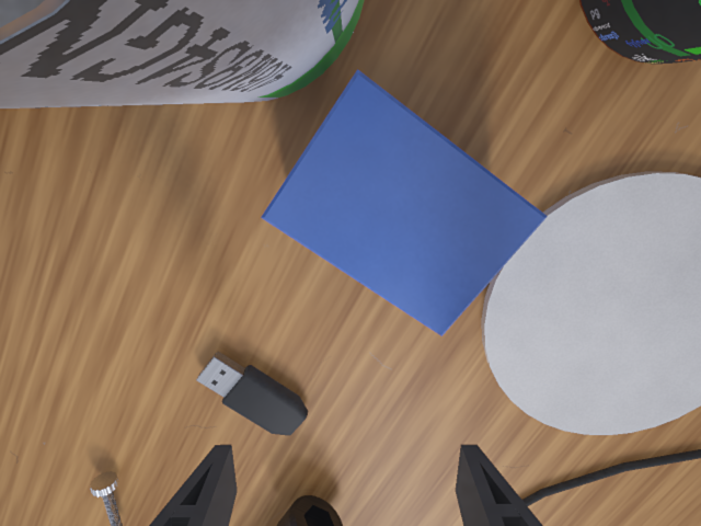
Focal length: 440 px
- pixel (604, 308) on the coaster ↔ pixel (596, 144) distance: 2 inches.
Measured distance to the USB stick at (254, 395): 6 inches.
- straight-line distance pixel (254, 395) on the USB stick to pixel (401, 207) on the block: 4 inches.
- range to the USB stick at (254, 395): 6 inches.
